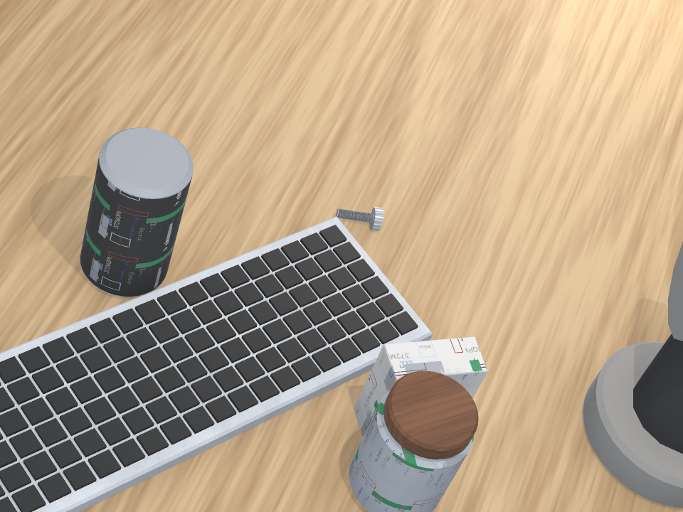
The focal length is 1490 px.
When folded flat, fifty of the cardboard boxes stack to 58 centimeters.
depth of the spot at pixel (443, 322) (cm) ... 118
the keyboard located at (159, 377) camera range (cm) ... 106
